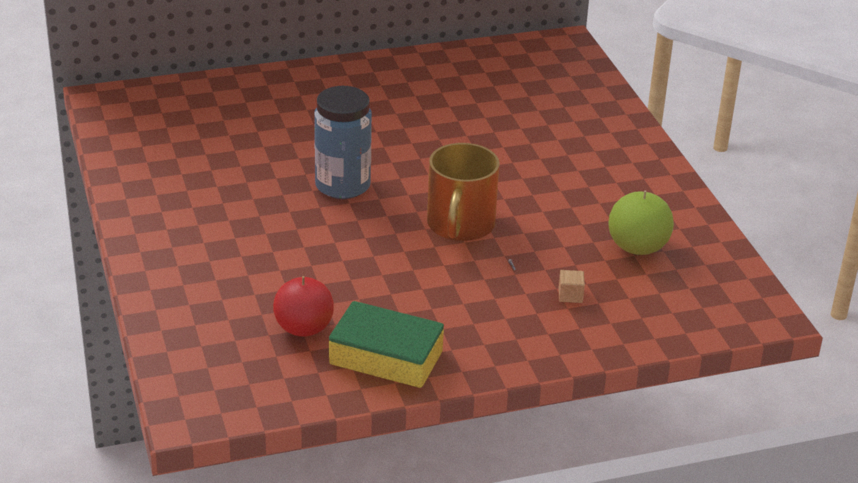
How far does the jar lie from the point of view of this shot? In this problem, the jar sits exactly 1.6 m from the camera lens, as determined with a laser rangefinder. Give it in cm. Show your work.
Depth = 160.0 cm (as stated)
There's nothing to calculate: the depth is 160.0 cm.
